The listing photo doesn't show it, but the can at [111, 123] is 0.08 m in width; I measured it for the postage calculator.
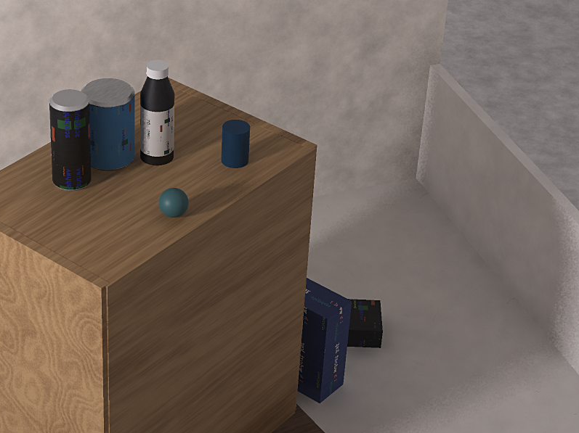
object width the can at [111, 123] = 0.08 m
